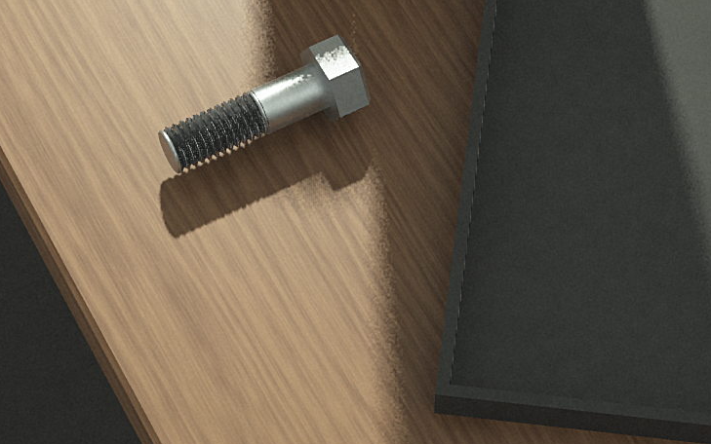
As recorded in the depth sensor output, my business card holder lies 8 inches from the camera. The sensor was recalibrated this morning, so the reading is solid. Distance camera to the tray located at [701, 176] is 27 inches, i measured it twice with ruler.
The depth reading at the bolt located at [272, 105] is 27 inches.
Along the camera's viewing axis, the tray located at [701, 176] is 27 inches out.
